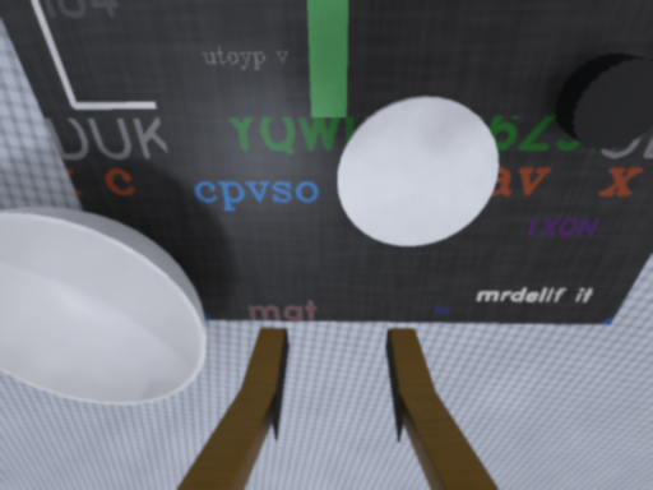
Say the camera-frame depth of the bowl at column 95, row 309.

275 mm

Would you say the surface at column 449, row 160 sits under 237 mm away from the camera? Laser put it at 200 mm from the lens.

Yes

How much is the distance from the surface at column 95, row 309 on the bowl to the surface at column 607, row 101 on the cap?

330 mm

